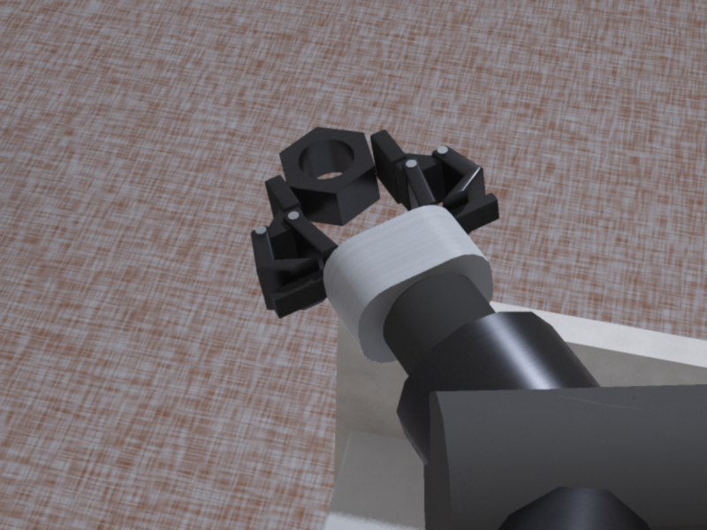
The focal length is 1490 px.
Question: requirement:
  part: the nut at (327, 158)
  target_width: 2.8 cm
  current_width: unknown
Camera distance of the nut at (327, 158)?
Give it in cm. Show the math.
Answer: Physical span ≈ 3.7 cm
Opposite edges: (295, 195), (370, 154)
Span in pixels = √((370 - 295)² + (195 - 154)²) = 85 px
Depth = focal length · physical span / span in pixels = 1490 · 3.7 / 85 = 64.9 cm
